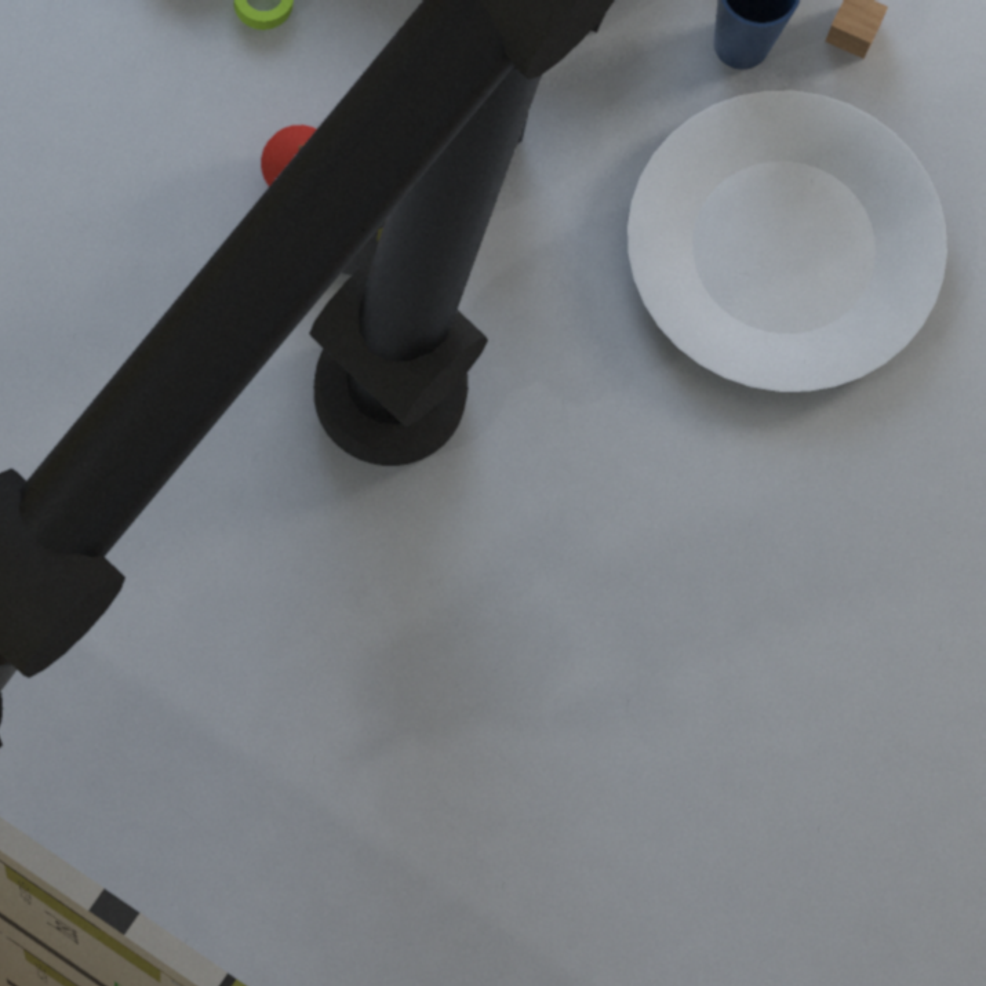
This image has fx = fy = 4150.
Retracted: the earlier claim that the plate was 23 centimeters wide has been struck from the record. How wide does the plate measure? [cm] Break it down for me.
Depth ≈ 330.5 cm
Endpoints: (628, 241), (945, 241)
Size in the image = 945 − 628 = 317 px
Actual size = depth × size in the image ÷ focal length = 330.5 × 317 ÷ 4150 = 25.2 cm
